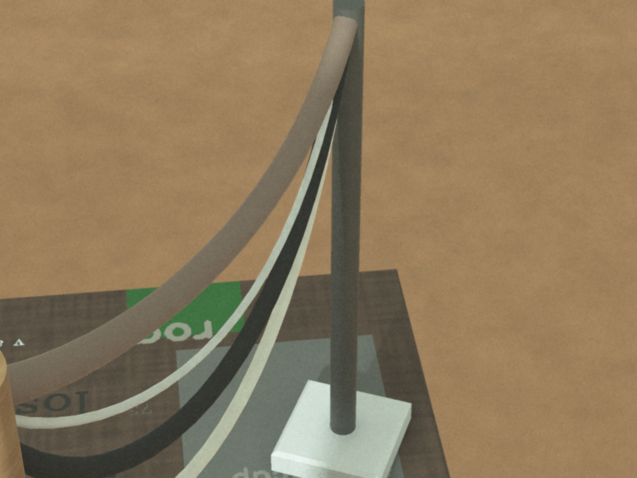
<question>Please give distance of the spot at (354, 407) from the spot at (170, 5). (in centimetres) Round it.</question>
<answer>approximately 174 cm</answer>
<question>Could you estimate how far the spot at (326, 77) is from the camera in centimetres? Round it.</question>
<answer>approximately 62 cm</answer>
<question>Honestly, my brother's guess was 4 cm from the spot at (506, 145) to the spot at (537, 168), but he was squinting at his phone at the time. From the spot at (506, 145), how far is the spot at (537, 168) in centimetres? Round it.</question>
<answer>approximately 7 cm</answer>
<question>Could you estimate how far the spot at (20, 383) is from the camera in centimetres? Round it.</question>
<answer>approximately 39 cm</answer>
